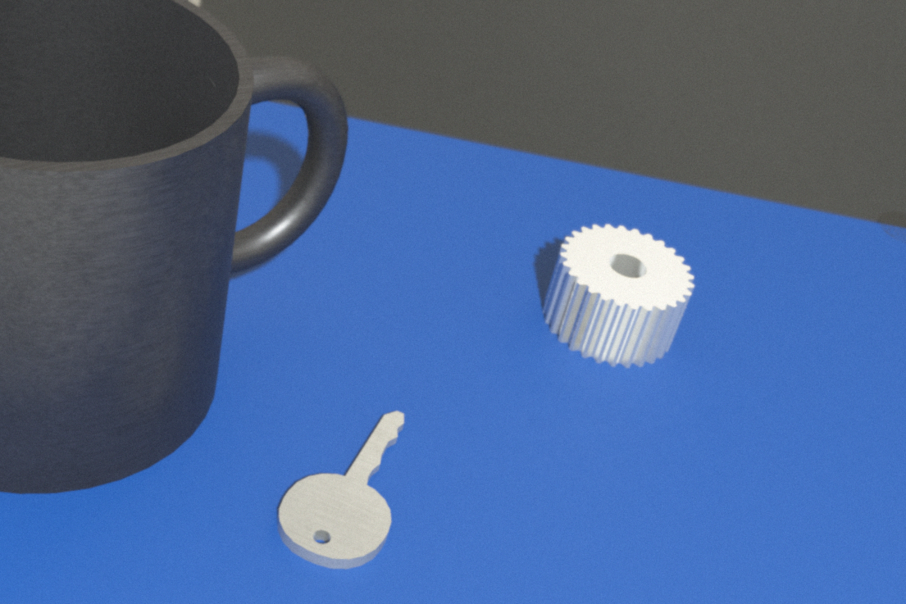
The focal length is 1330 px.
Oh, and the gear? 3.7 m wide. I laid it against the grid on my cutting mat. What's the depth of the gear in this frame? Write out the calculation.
3.7 m can't be right, so I'll go by the picture.
True span ≈ 3.7 cm
Edge pixels: (553, 271), (680, 320)
Span in pixels = √((680 − 553)² + (320 − 271)²) = 136 px
Distance = focal length × true span / span in pixels = 1330 × 3.7 / 136 = 36.2 cm
